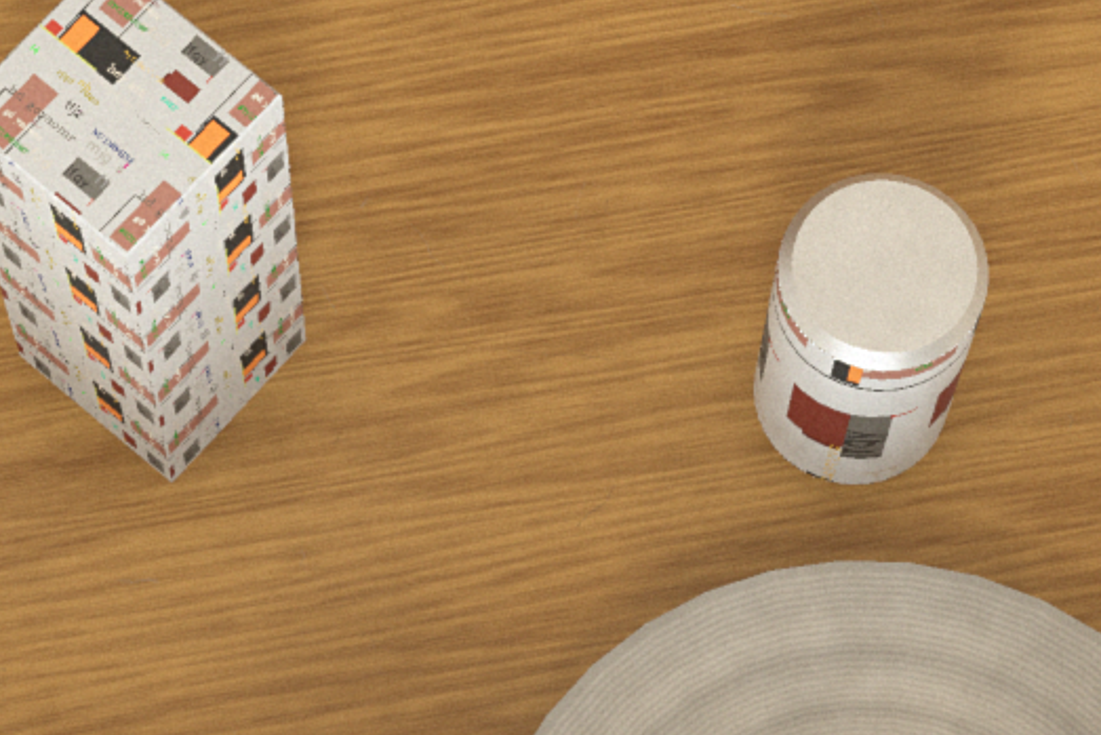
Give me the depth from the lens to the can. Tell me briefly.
About 1.29 m from the camera.
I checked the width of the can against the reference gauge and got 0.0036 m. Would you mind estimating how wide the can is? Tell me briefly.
That 0.0036 m doesn't fit this picture. I'd estimate 0.06 m.
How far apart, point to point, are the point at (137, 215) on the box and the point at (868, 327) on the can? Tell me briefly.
Roughly 0.24 m in a straight line.
